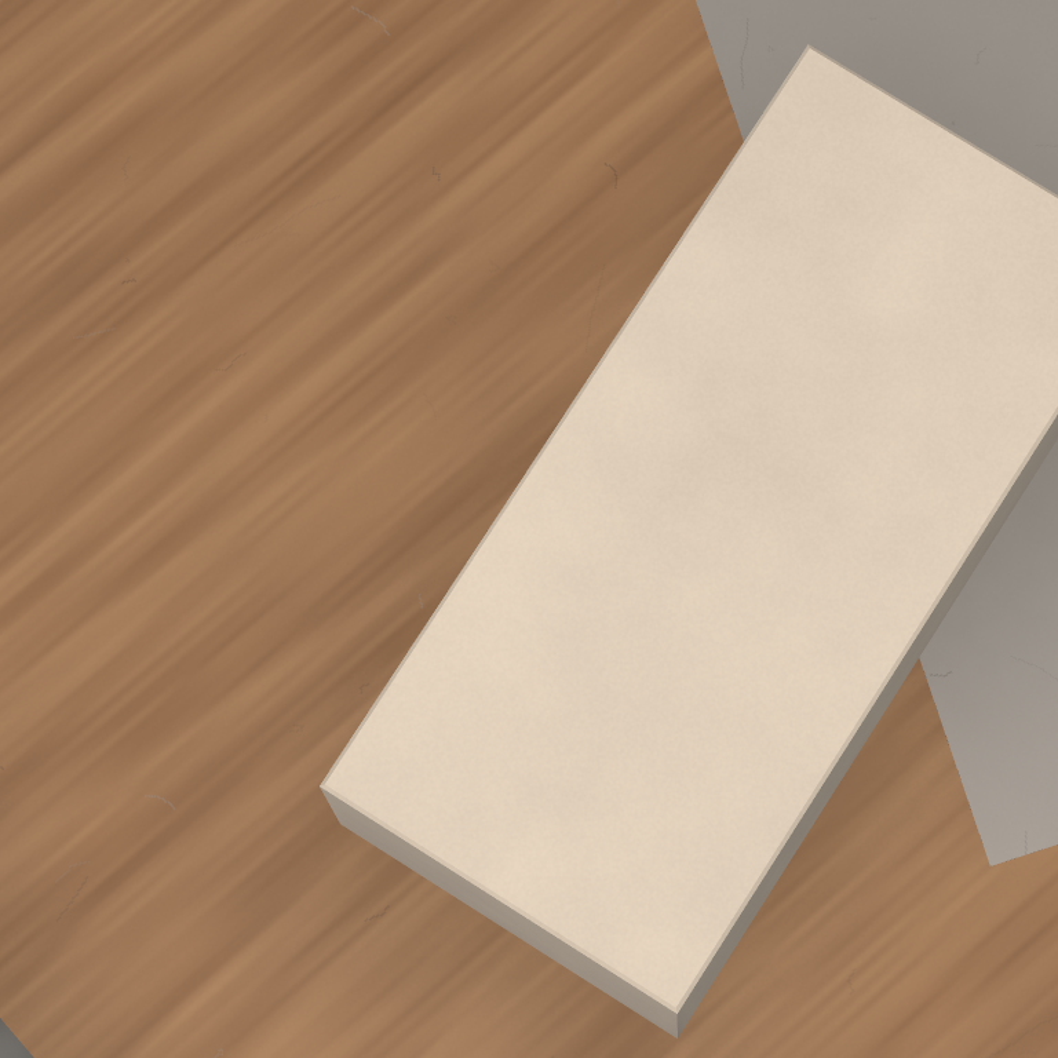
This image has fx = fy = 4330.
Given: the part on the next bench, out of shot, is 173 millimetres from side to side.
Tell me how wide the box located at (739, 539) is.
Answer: 84 millimetres
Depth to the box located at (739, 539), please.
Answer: 838 millimetres
